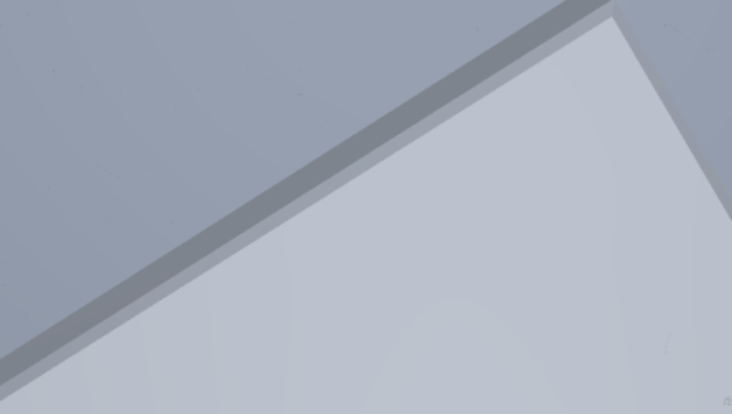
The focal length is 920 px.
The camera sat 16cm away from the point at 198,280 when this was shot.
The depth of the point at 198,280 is 16cm.
